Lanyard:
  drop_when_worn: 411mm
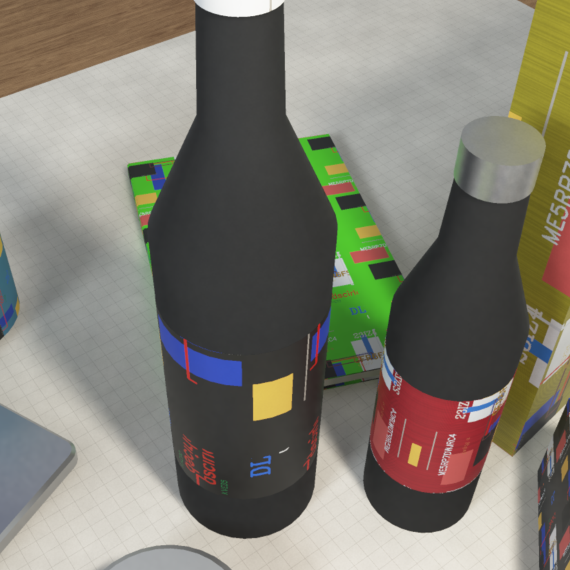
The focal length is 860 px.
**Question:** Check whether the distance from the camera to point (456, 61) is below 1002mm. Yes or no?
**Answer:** Yes

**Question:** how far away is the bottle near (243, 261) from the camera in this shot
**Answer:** 314mm

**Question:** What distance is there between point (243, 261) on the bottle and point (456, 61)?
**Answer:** 537mm

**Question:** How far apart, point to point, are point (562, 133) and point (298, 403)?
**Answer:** 159mm

